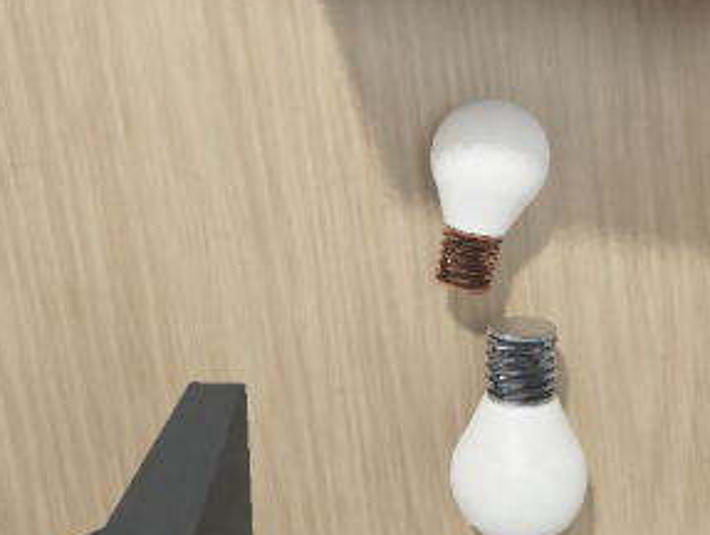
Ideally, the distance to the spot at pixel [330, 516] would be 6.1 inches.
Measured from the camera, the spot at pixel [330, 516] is 11.4 inches away.
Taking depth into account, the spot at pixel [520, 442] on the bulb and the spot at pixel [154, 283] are 3.7 inches apart.
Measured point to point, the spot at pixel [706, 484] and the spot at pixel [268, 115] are 5.7 inches apart.
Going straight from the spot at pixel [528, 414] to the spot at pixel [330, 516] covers 2.5 inches.
